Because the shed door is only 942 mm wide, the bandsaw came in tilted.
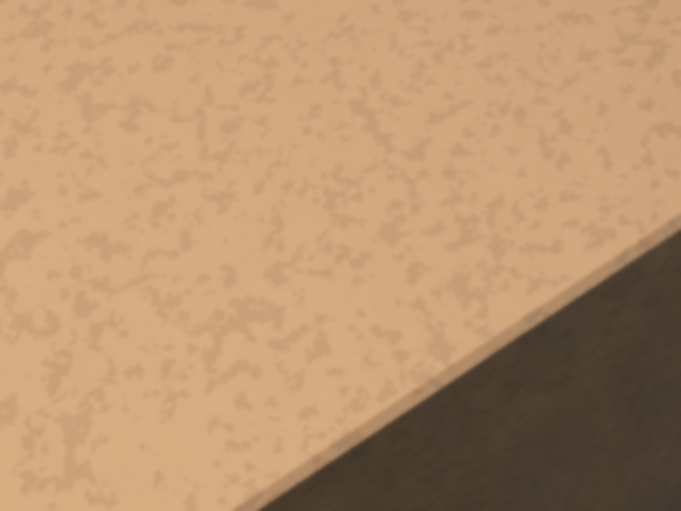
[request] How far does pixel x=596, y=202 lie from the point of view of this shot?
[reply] ~94 mm
